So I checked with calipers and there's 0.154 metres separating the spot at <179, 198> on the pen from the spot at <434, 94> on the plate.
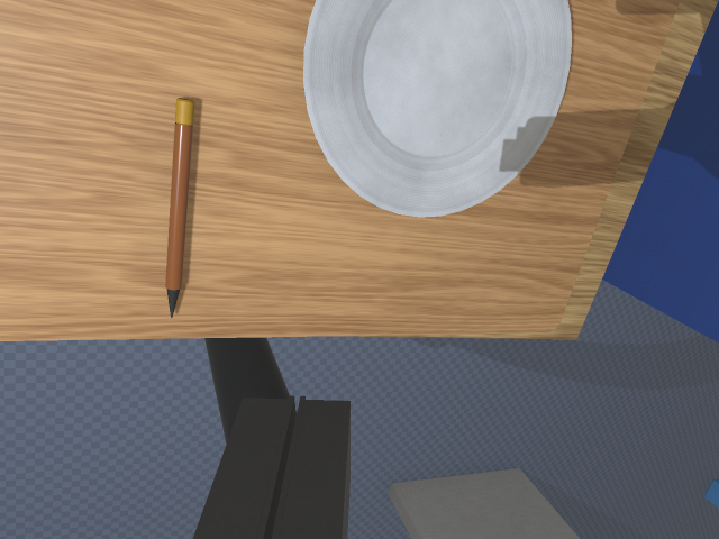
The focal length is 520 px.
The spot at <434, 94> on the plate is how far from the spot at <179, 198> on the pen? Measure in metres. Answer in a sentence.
The 3D distance between the spot at <179, 198> on the pen and the spot at <434, 94> on the plate comes to 0.154 metres.
